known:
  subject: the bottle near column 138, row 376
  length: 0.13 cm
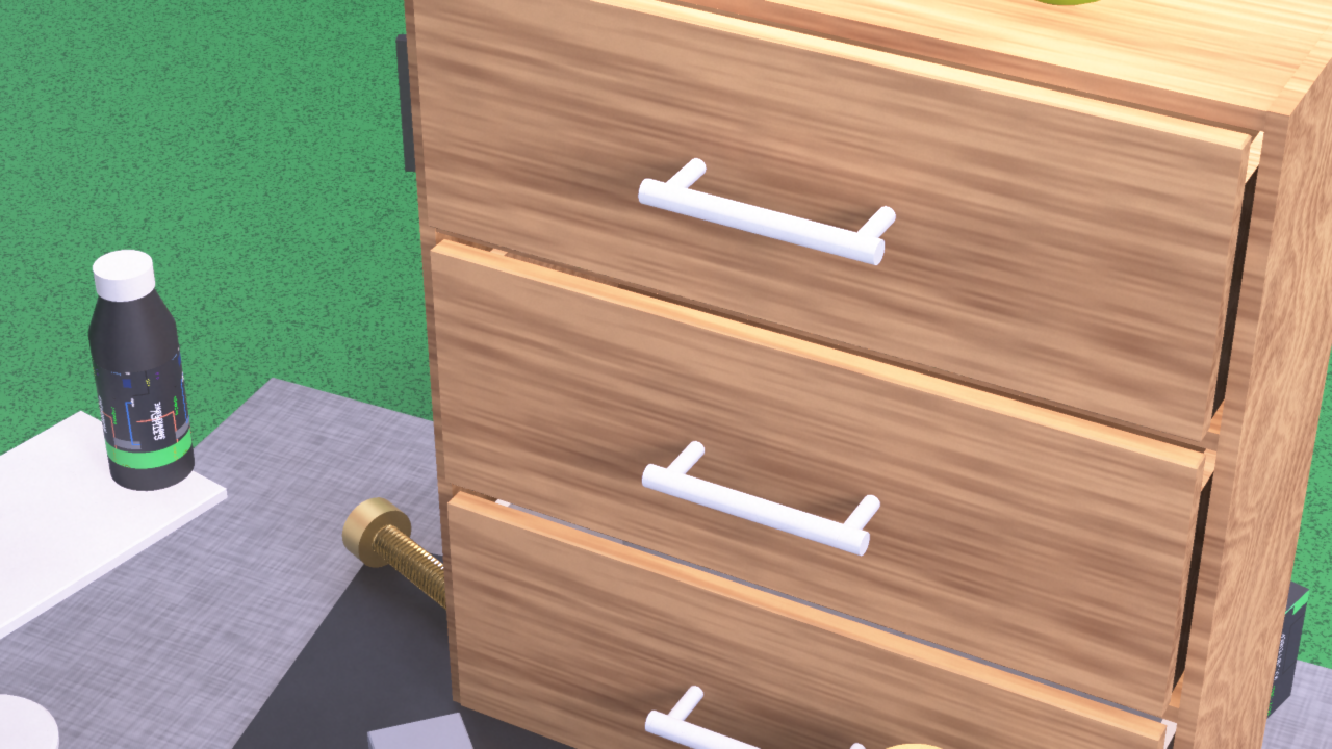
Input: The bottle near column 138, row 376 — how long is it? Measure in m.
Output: That 0.13 cm doesn't fit this picture. I'd estimate 0.13 meters.
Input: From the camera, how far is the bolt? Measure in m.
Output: Estimated at 1.42 meters.
